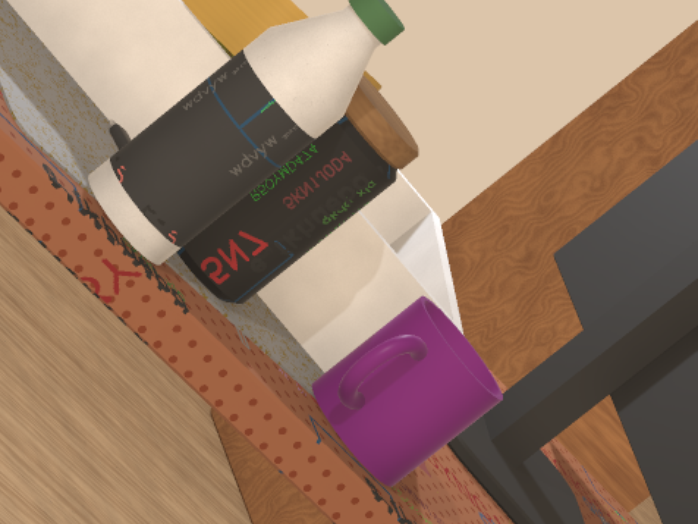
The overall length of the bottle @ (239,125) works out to 0.18 m.
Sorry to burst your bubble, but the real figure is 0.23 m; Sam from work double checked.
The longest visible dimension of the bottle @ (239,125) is 0.23 m.
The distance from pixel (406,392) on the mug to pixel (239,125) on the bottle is 0.27 m.
